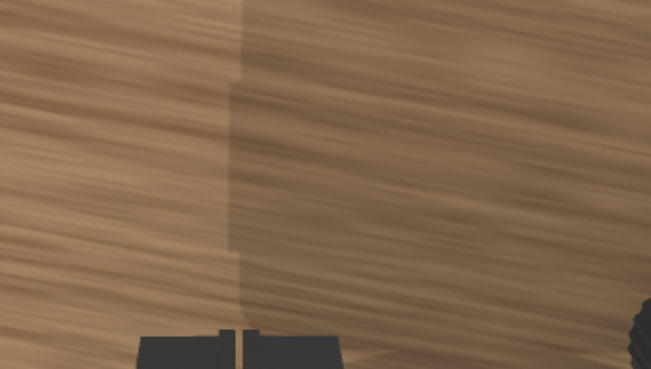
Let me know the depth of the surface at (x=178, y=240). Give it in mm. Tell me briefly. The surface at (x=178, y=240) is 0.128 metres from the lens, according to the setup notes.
It's 128 mm.
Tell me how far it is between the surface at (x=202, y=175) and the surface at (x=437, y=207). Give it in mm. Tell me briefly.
I get 32 mm.
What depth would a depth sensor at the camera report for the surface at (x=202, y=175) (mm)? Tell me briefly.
It's 124 mm away.
